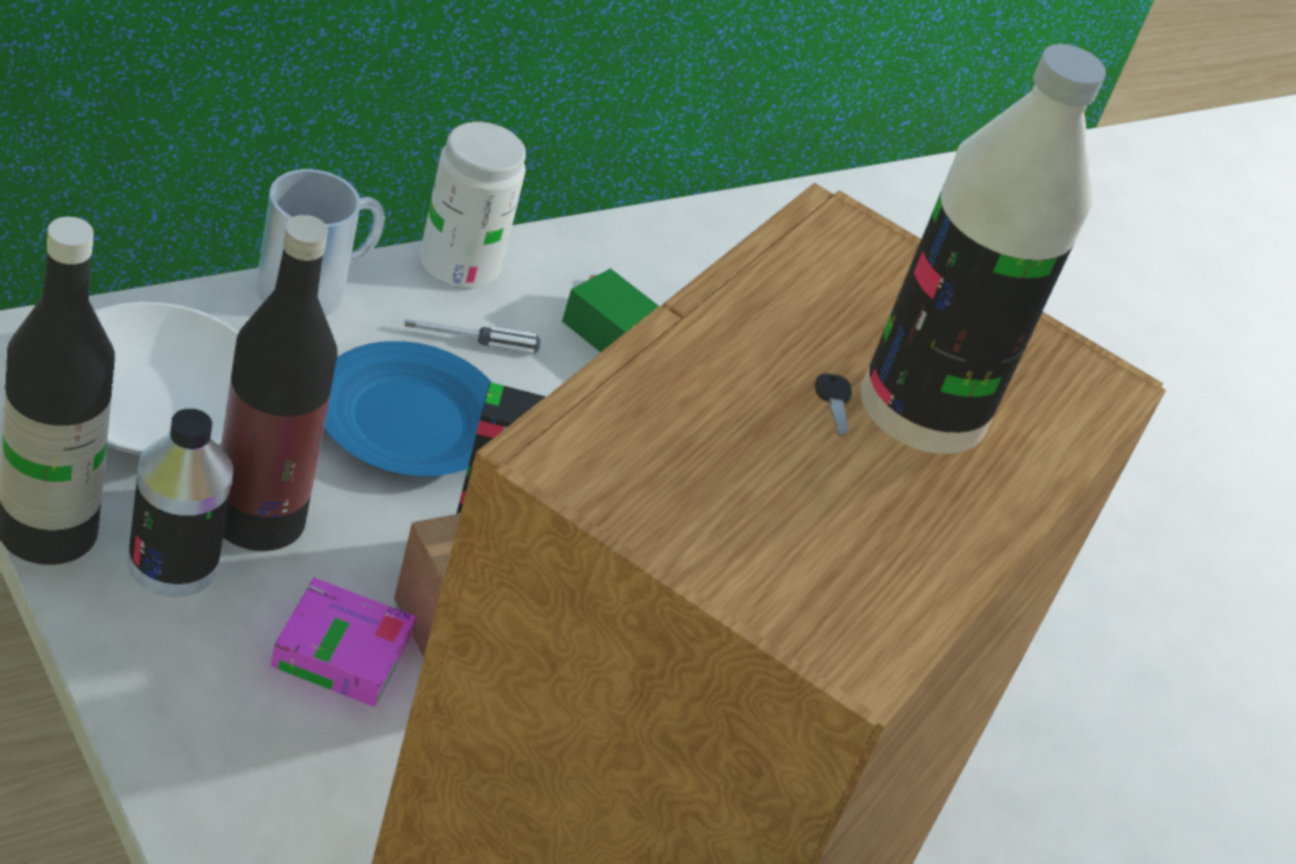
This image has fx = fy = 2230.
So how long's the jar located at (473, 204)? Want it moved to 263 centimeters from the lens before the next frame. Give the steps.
Depth: about 201.6 cm
Edge pixels: (455, 285), (491, 124)
Span in pixels = sqrt((491 - 455)^2 + (285 - 124)^2) = 165 px
Physical span = depth * span in pixels / focal length = 201.6 * 165 / 2230 = 14.9 cm
